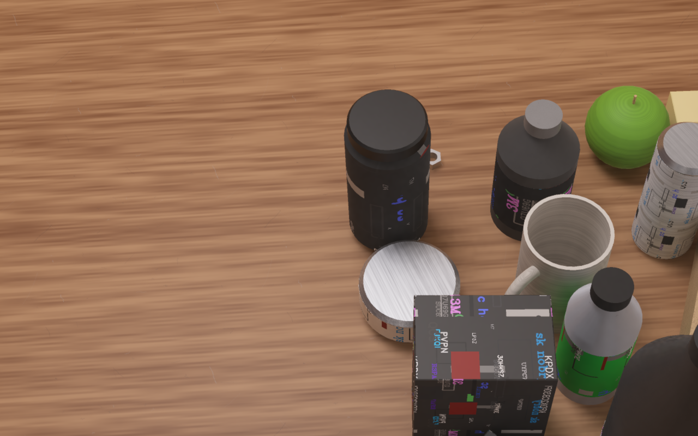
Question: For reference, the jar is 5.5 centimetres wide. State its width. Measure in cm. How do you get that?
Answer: Physical size = 5.5 cm (from the question)
There's nothing to calculate: the width is 5.5 cm.
